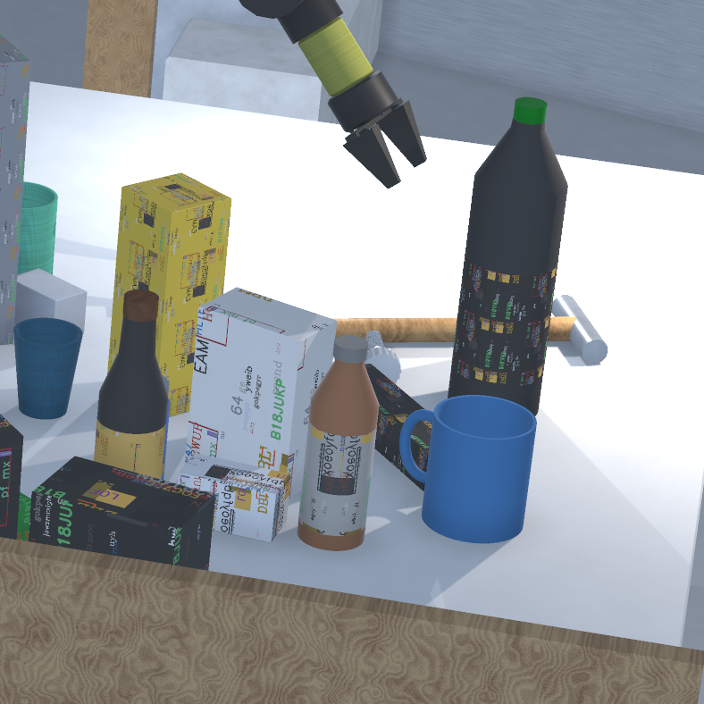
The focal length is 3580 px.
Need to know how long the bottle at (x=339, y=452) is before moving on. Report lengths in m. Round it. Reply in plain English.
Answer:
Approximately 0.2 m.
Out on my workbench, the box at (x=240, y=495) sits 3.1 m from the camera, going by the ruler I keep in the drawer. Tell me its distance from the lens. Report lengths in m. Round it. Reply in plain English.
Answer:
3.1 m.
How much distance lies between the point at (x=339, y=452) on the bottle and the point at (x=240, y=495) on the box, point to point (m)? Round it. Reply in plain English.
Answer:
I get 0.1 m.
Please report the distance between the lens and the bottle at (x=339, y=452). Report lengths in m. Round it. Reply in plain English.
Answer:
Depth: 3.1 m.
